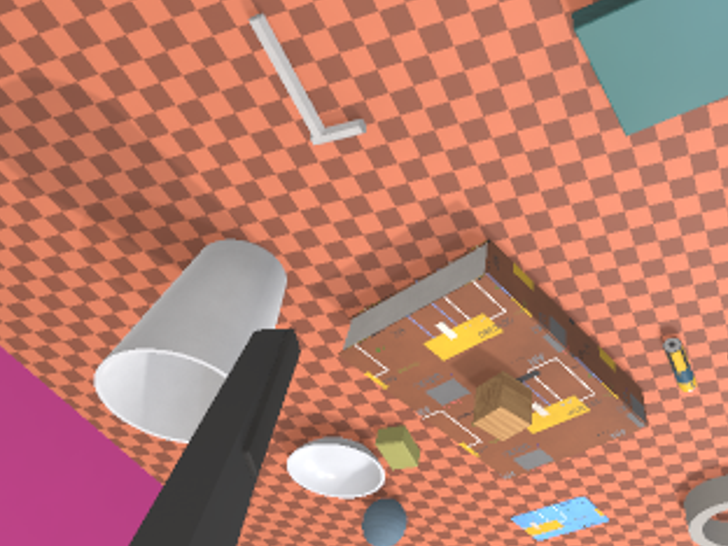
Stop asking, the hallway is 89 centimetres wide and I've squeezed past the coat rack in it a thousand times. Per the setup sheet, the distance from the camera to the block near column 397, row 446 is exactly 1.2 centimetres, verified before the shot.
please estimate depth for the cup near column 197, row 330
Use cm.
41.1 centimetres
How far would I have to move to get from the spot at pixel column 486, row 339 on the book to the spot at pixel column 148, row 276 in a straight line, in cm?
25.5 centimetres
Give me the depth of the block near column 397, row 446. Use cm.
That 1.2 centimetres doesn't fit this picture. I'd estimate 59.5 centimetres.
